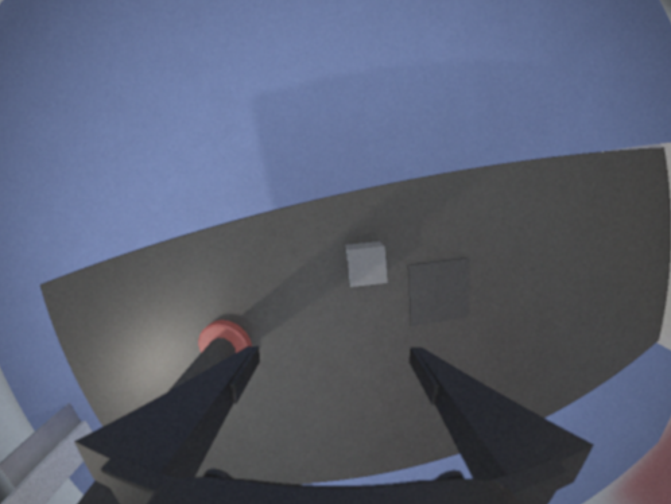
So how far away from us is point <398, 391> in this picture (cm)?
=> 45.6 centimeters
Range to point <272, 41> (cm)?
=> 113.6 centimeters
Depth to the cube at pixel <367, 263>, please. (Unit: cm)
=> 37 centimeters
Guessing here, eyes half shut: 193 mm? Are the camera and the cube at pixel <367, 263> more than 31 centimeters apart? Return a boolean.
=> True
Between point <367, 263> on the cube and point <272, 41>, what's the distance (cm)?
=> 134.8 centimeters
